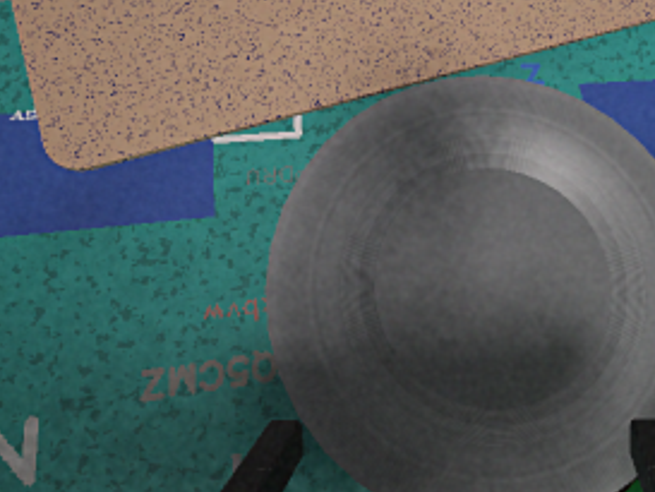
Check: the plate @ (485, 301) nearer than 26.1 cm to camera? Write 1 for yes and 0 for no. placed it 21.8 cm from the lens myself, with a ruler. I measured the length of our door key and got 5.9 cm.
1
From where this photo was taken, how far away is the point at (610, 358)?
20.7 cm
